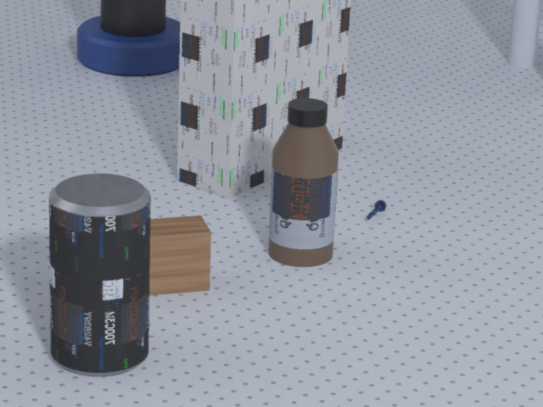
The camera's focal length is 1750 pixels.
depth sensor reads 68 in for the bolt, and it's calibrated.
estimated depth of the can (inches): 53.4
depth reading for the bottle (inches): 62.1
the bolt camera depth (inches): 68
